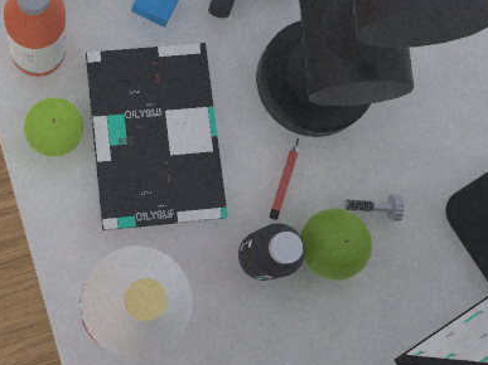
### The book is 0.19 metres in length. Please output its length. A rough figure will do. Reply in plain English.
The longest visible dimension of the book is 0.19 metres.

